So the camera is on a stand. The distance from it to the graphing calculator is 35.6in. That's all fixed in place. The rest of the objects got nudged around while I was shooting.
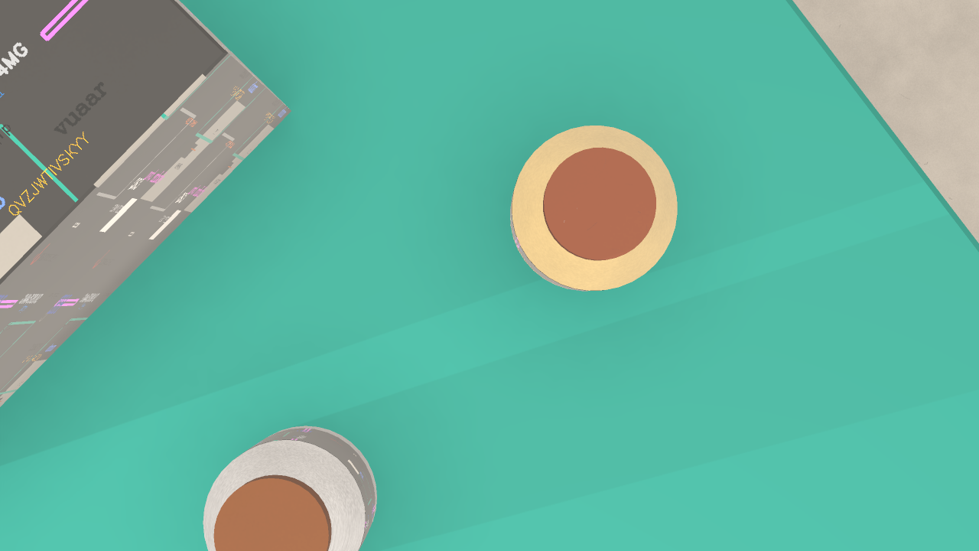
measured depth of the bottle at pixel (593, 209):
28in
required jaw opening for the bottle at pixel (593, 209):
1.8in
